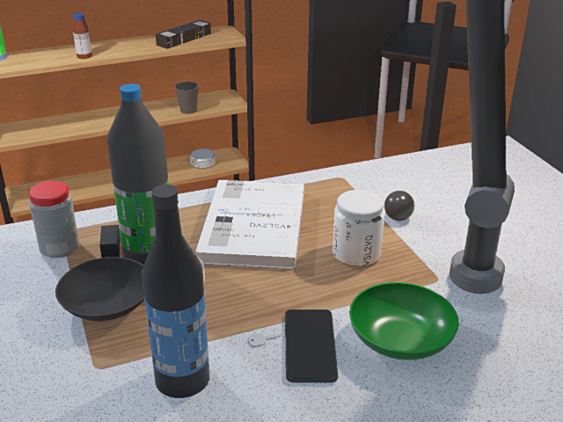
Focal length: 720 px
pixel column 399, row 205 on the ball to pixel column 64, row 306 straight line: 0.605 m
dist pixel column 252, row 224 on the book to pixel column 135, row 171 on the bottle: 0.265 m
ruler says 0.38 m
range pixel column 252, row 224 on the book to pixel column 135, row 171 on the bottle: 0.38 m
